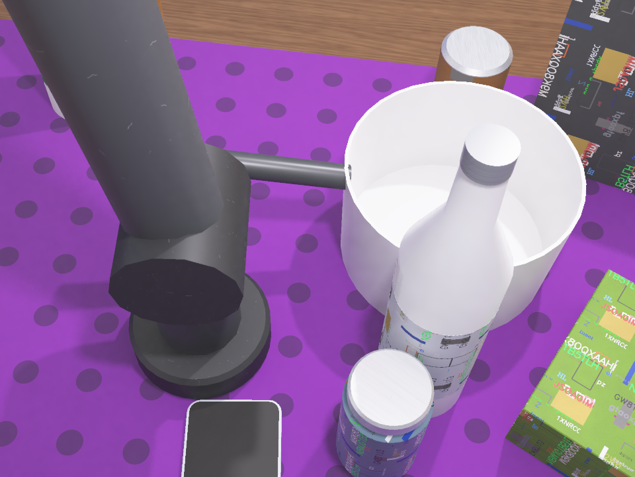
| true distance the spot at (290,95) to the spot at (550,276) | 0.33 m |
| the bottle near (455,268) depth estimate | 0.49 m |
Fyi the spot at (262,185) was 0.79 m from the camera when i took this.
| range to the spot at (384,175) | 0.8 m |
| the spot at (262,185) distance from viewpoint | 0.79 m |
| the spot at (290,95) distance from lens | 0.86 m |
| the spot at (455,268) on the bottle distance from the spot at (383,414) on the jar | 0.12 m |
